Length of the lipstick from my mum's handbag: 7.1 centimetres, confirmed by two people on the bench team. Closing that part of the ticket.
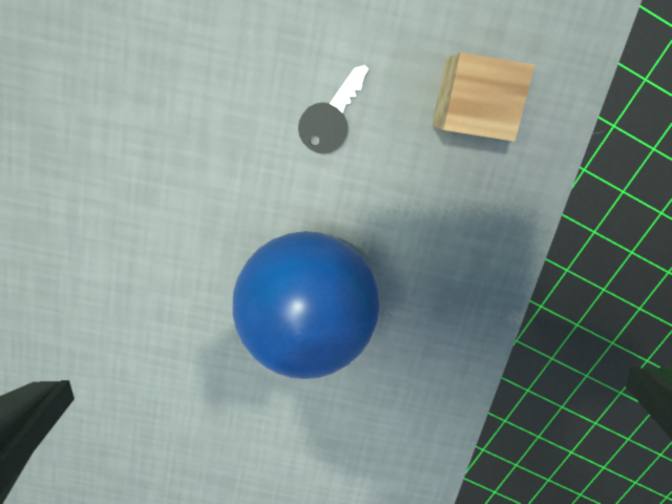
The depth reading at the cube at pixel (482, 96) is 16.6 centimetres.
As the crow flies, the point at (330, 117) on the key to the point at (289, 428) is 15.2 centimetres.
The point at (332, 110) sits 19 centimetres from the camera.
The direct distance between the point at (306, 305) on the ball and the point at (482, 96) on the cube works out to 9.3 centimetres.
